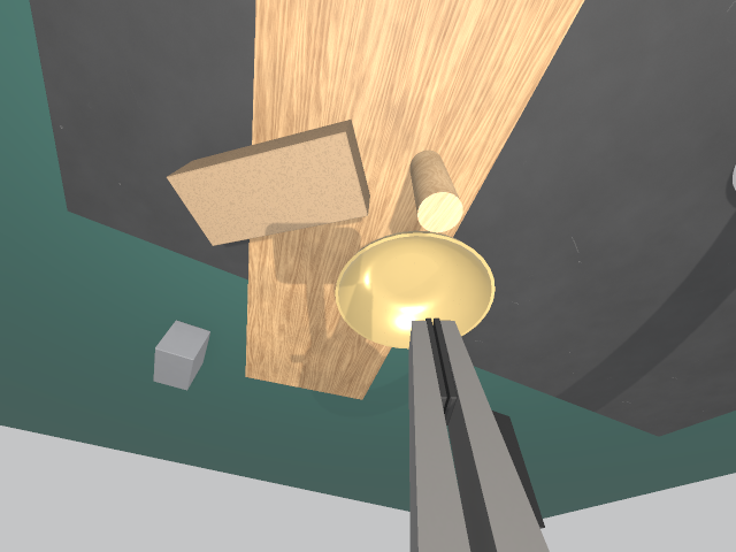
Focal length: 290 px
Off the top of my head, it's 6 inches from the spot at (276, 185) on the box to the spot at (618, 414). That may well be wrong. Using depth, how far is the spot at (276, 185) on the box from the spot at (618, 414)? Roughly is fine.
Roughly 25 inches in a straight line.

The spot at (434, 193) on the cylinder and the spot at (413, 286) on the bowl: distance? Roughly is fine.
Roughly 7 inches.

